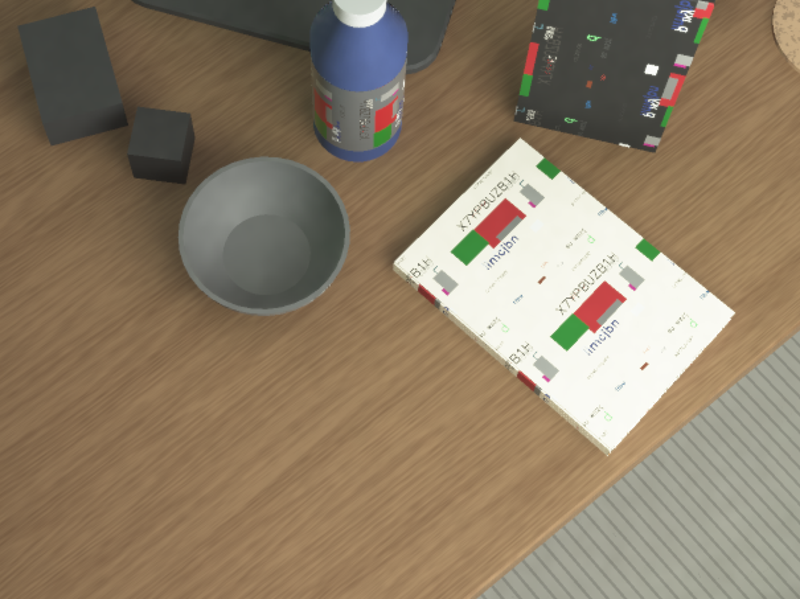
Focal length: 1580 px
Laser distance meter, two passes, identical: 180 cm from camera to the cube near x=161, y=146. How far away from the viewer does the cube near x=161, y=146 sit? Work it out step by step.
Distance ≈ 180.0 cm (given)
There's nothing to calculate: the depth is 180.0 cm.
